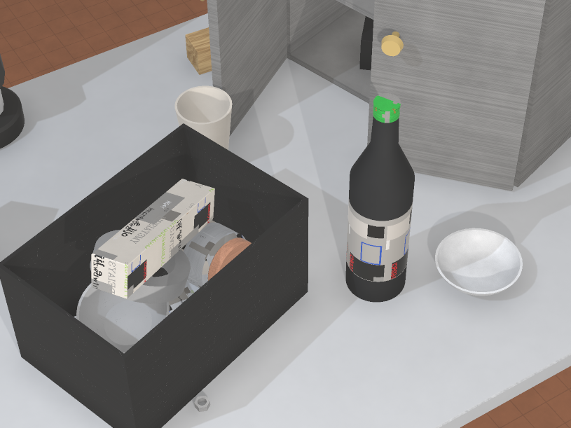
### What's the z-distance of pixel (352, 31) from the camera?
193 cm

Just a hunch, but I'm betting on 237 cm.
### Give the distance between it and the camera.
193 cm

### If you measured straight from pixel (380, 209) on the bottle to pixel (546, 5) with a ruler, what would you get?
32 cm

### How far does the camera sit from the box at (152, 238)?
139 cm

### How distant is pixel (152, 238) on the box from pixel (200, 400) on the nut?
22 cm

